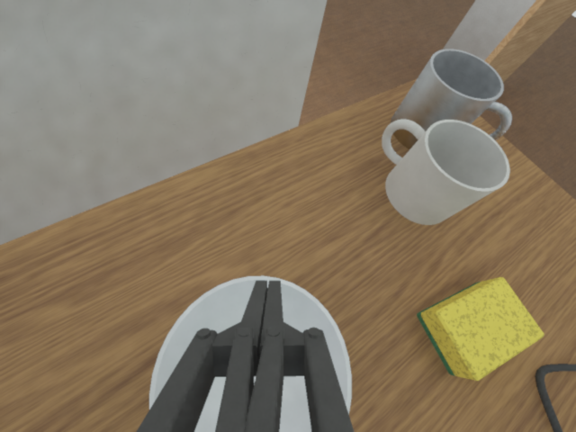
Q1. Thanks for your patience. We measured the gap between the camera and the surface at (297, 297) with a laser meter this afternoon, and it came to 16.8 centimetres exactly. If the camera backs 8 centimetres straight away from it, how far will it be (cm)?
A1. 24.8 centimetres

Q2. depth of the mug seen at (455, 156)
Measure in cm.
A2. approx. 24 centimetres

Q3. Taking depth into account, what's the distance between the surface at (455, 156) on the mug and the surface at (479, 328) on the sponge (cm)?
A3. approx. 15.4 centimetres

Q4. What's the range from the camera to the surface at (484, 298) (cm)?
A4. approx. 18.9 centimetres

